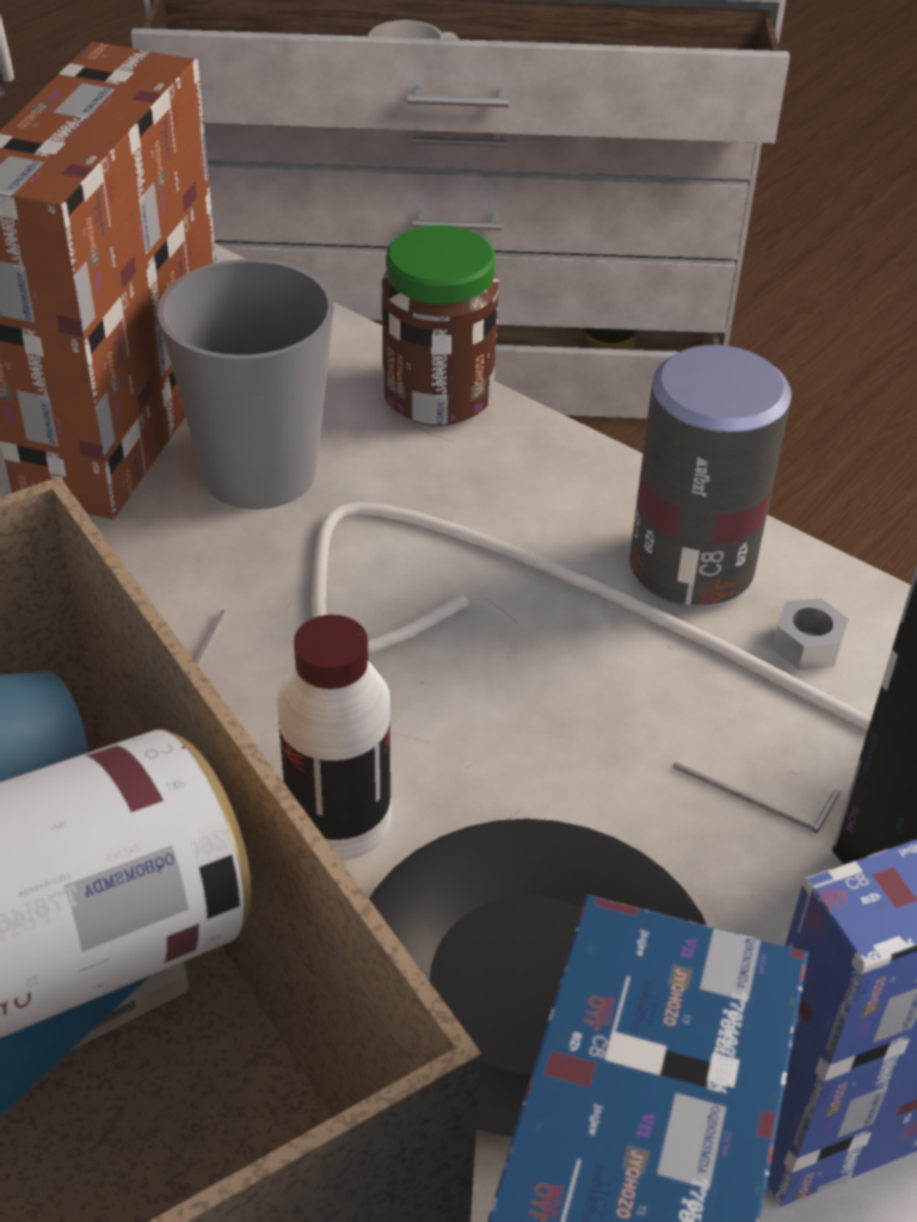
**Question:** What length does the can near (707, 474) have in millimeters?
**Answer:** About 132 mm

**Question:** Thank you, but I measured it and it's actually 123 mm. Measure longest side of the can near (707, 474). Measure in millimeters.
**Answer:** 123 mm

